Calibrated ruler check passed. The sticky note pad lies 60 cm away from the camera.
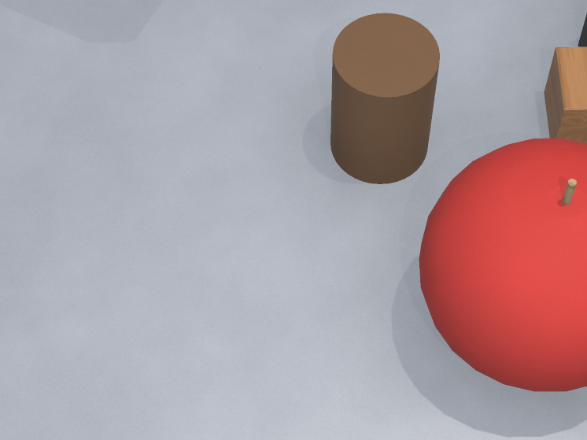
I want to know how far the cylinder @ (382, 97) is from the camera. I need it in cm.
approximately 43 cm
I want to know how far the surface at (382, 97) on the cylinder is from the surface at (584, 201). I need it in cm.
approximately 8 cm
